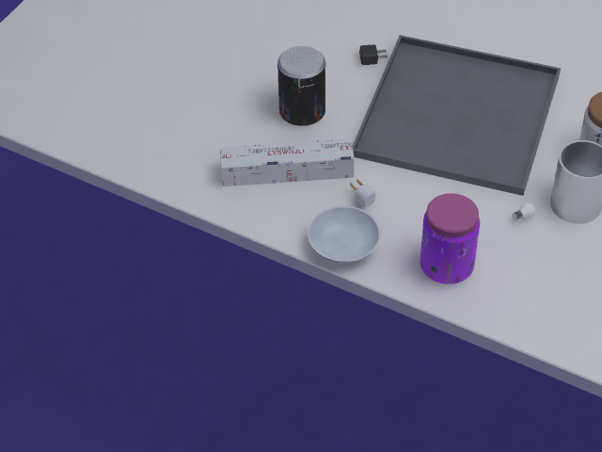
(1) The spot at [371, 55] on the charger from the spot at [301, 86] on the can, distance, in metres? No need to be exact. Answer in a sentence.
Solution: That's roughly 0.2 m.
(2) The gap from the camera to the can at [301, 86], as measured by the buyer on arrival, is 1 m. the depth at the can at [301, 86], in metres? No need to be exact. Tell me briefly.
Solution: 1 m.
